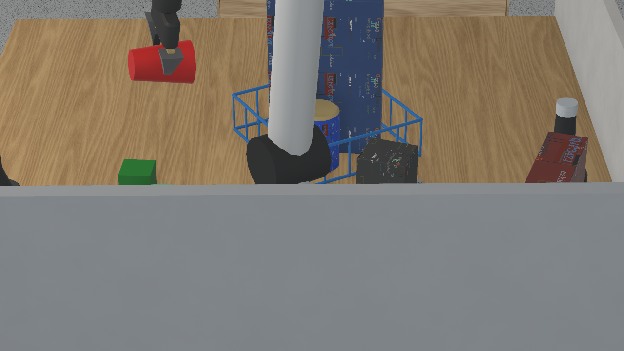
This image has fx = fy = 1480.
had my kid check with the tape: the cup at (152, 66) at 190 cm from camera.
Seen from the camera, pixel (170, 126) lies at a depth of 196 cm.
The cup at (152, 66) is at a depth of 190 cm.
